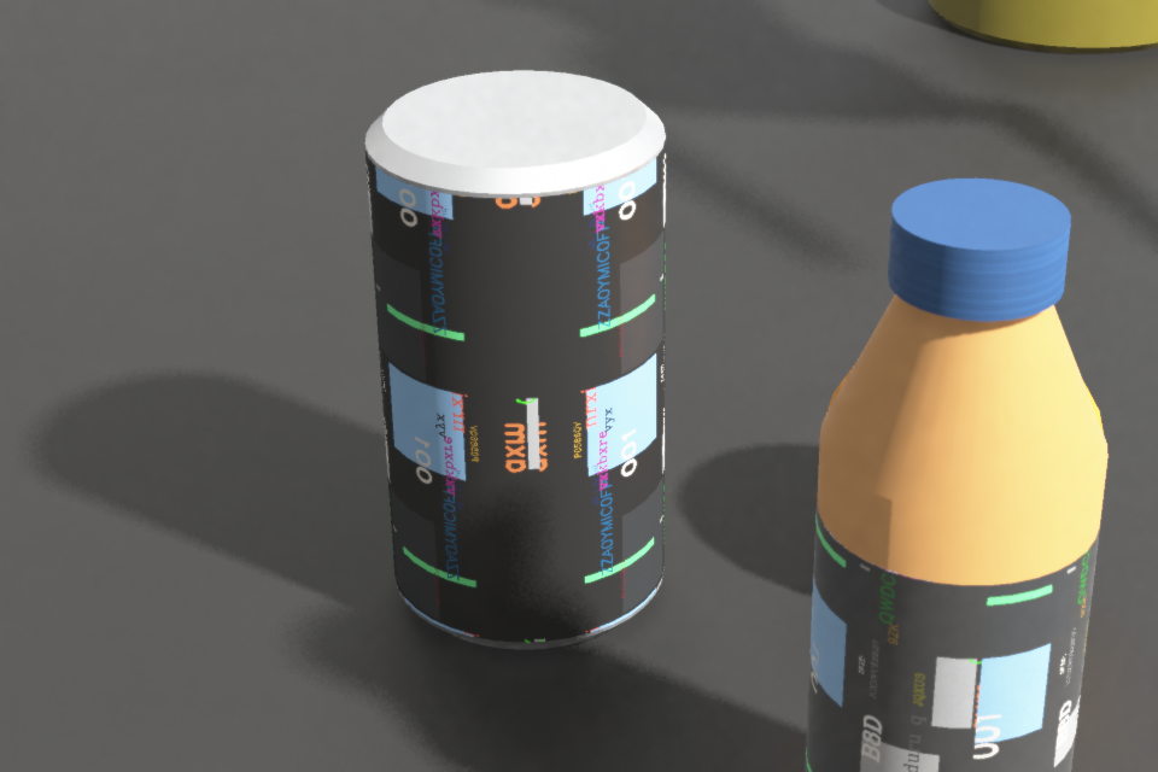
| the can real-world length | 13.3 centimetres |
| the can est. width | 6.4 centimetres |
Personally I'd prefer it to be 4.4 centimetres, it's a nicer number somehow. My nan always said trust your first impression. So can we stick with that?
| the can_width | 6.4 centimetres |
